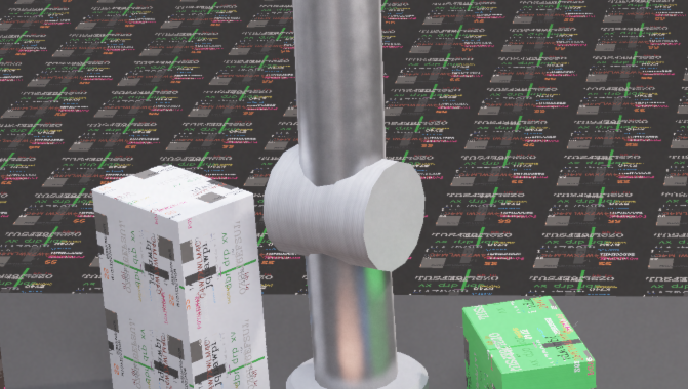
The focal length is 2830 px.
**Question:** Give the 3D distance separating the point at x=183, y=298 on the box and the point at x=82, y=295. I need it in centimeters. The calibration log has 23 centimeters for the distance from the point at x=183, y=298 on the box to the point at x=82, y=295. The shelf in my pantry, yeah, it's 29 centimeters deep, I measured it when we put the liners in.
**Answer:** 23 cm

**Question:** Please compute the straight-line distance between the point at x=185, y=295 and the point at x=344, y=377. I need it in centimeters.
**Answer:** roughly 9 cm

